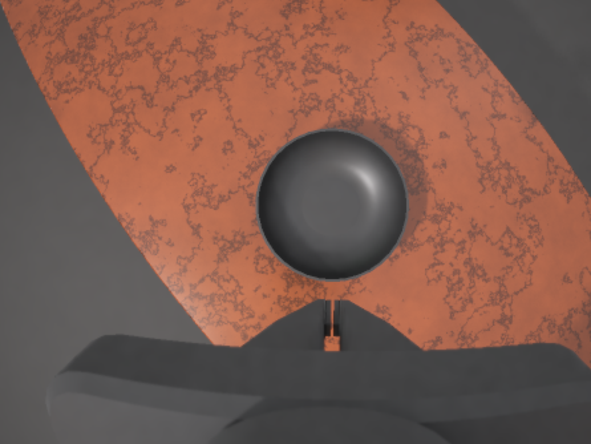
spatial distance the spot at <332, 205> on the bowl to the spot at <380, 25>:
25.6cm
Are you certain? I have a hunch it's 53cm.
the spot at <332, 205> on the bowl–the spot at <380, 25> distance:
25.6cm
